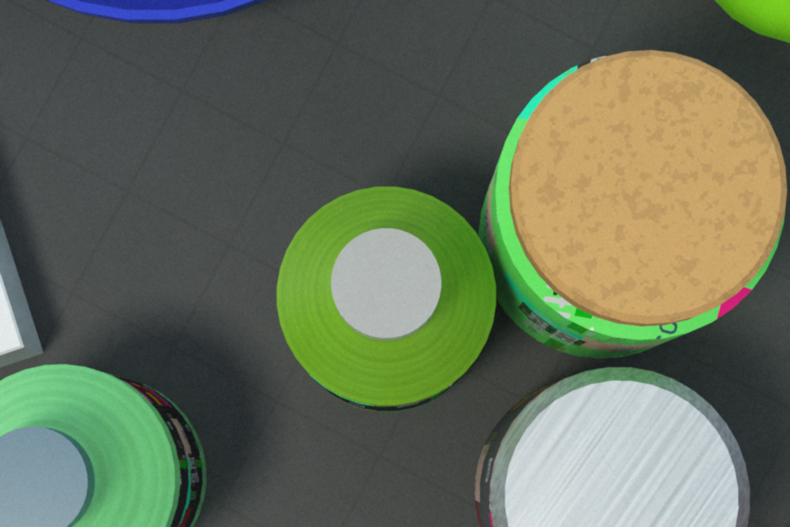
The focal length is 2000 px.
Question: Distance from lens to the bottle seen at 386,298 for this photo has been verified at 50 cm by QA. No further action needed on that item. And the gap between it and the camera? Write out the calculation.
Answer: Distance from the camera = 50.0 cm, as given
Answer: 50.0 cm
